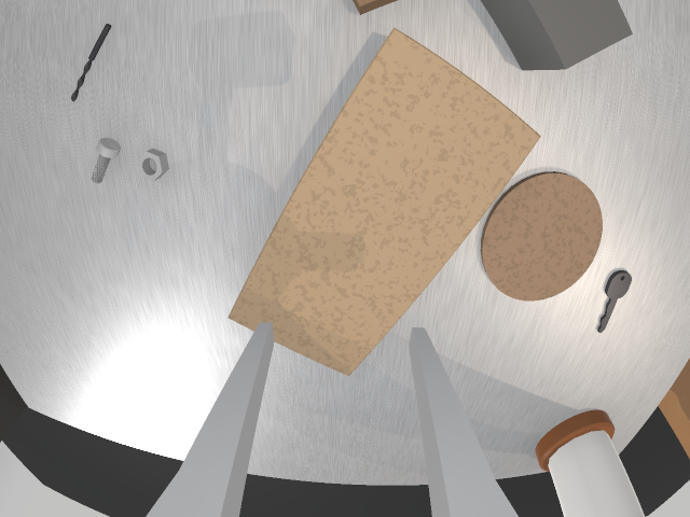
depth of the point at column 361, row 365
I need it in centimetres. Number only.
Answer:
24.6
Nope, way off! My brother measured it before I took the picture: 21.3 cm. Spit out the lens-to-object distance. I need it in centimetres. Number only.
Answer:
21.3
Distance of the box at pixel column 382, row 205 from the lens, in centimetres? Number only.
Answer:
13.8
